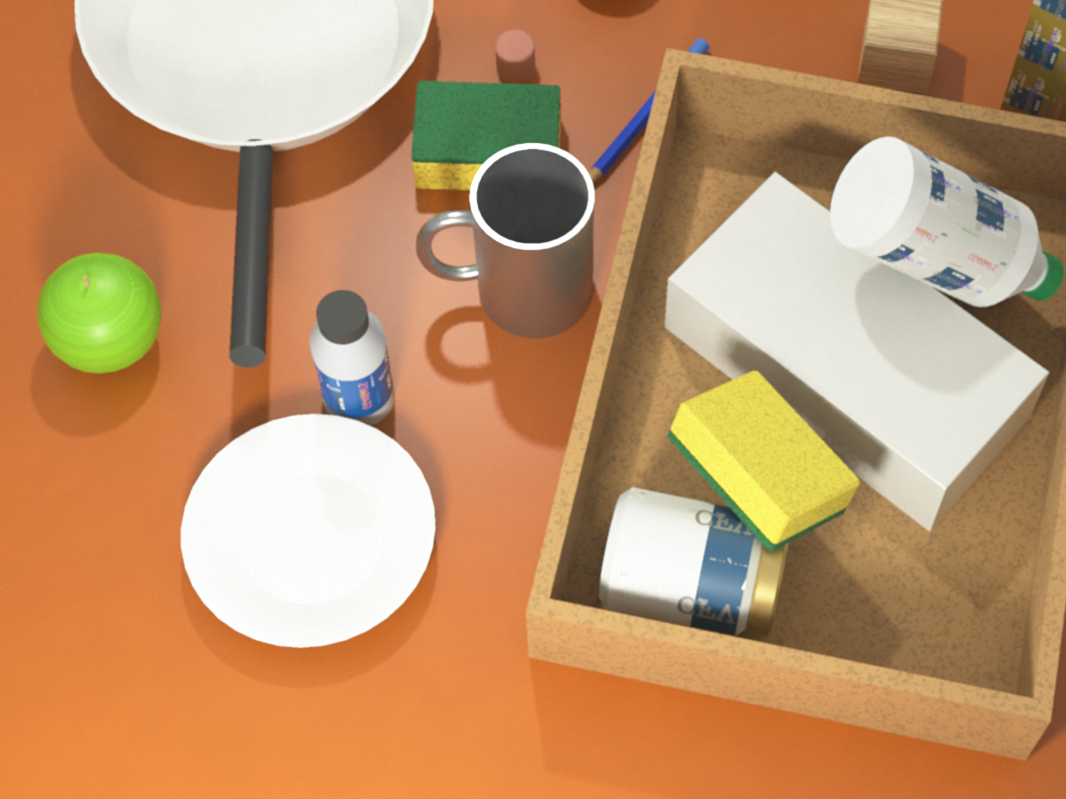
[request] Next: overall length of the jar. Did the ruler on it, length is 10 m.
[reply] Roughly 10 cm. The 10 m figure must have the wrong number or unit.
